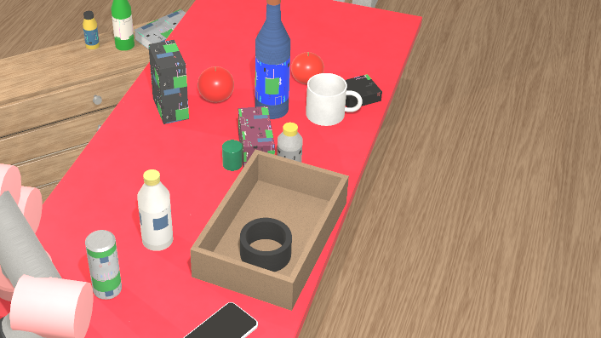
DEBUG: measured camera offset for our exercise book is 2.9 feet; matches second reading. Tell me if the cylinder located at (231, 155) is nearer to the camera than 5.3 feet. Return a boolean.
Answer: false
